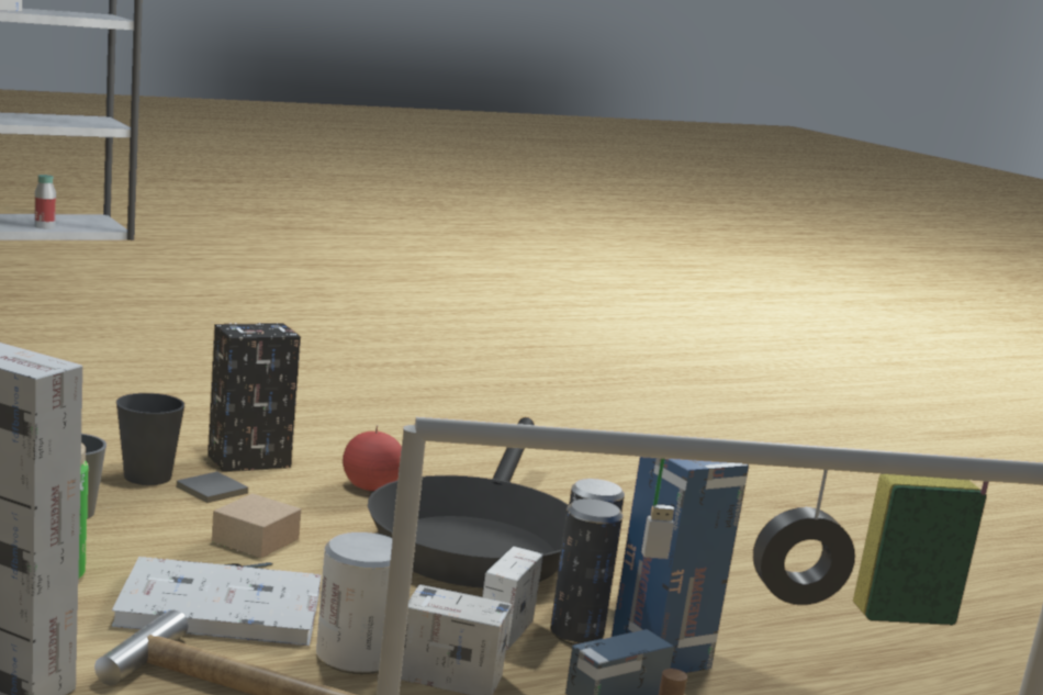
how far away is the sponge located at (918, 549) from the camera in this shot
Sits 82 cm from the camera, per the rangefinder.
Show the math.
Depth = 82.0 cm (as stated)
No estimate is needed, so the answer is 82.0 cm.
